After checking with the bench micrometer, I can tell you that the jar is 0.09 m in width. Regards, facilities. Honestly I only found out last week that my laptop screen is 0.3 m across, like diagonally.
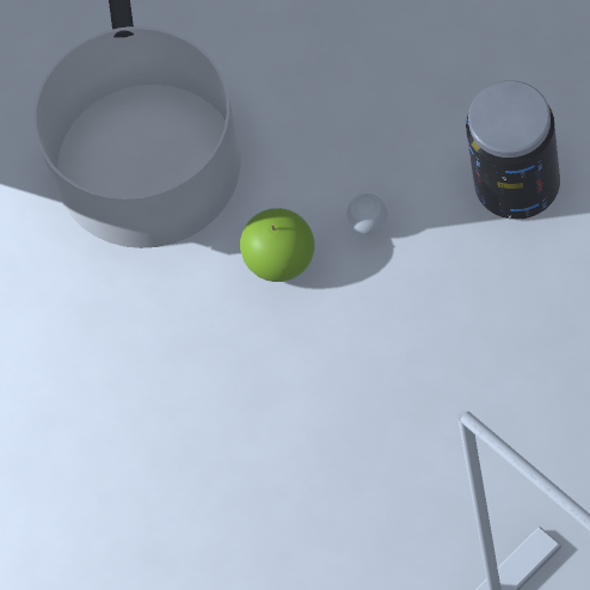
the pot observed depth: 4.19 m
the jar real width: 0.09 m
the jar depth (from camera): 4.02 m
